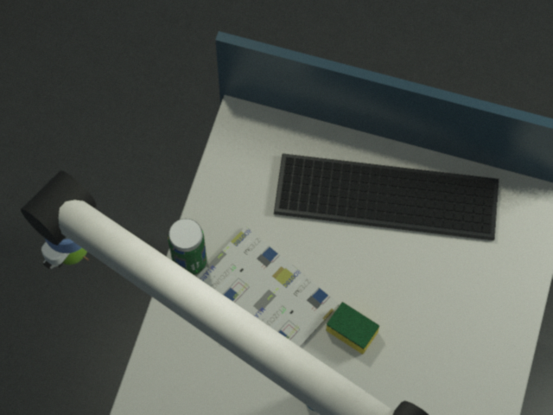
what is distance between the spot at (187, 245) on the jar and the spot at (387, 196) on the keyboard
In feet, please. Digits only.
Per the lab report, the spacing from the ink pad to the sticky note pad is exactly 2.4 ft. 1.4
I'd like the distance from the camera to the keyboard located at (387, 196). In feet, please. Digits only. 8.6
